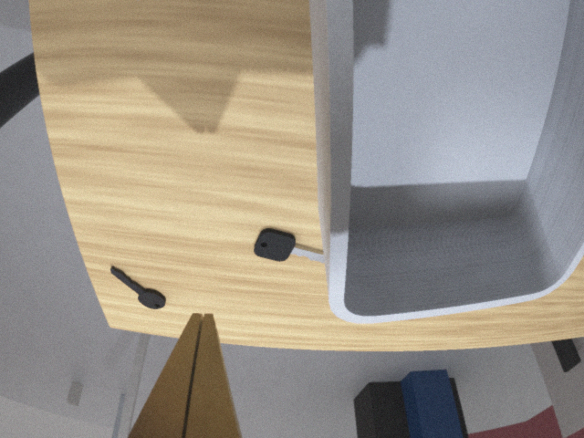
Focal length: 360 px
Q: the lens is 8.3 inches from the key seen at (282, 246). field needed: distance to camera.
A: 8.3 inches.
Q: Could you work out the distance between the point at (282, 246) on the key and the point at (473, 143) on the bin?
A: About 4.8 inches.
